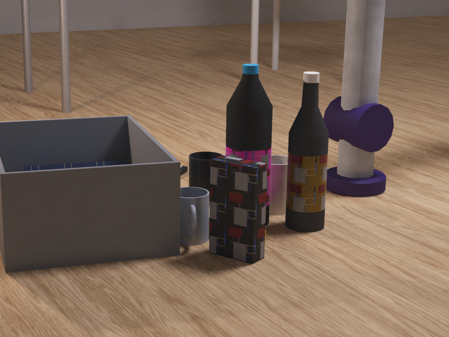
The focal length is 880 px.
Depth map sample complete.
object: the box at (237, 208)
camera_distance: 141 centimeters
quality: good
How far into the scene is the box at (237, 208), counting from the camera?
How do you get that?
Depth = 141.0 cm (your figure)
There's nothing to calculate: the depth is 141.0 cm.
